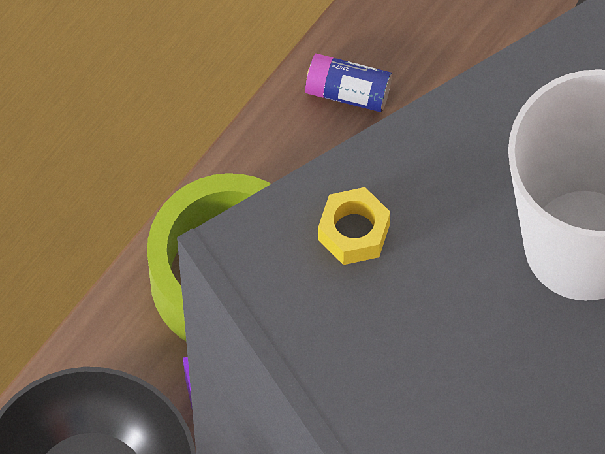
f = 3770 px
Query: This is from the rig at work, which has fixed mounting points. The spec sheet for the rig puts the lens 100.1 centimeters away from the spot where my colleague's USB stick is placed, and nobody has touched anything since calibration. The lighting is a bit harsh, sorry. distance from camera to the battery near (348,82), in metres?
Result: 2.36 meters.
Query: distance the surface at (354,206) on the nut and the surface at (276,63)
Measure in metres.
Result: 1.4 meters.
